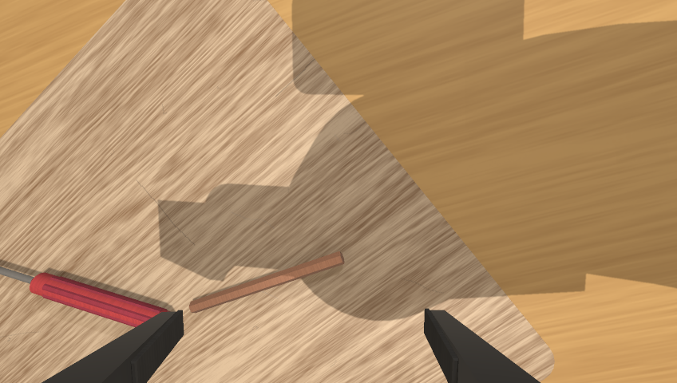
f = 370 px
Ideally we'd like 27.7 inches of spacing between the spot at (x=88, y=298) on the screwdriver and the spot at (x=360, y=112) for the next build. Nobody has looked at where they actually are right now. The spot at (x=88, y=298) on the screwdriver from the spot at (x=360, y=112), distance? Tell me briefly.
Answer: Roughly 6.1 inches.
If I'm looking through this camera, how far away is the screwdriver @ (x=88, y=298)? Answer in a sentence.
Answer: It's roughly 6.8 inches from the lens.
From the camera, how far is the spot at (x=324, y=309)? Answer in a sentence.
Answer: Its depth is about 6.5 inches.
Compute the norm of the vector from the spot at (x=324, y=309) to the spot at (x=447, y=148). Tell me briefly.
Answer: ~3.5 inches
